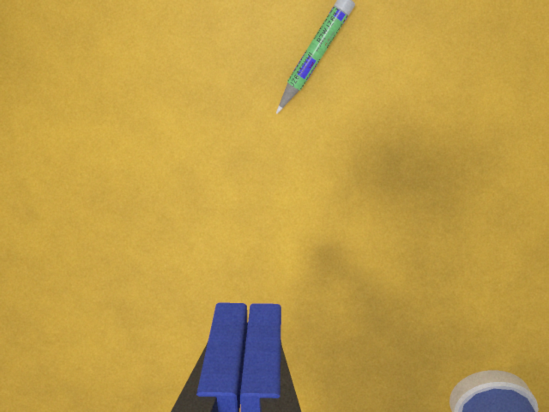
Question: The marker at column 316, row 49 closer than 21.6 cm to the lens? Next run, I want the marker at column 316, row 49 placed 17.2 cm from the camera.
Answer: no

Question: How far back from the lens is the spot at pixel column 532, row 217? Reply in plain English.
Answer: 38.4 cm or so.

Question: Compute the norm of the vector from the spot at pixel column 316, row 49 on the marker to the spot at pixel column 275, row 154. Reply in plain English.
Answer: They're about 10.2 cm apart.

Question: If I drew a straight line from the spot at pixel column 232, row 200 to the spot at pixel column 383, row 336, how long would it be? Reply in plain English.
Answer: Estimated: 23 cm.

